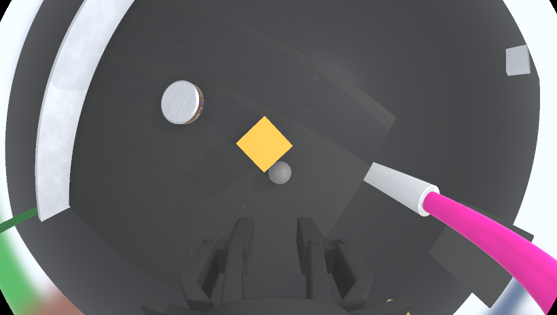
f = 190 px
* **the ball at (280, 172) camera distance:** 34.3 centimeters
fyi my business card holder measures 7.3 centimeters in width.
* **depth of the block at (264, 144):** 28.4 centimeters
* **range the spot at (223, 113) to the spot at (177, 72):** 14.1 centimeters
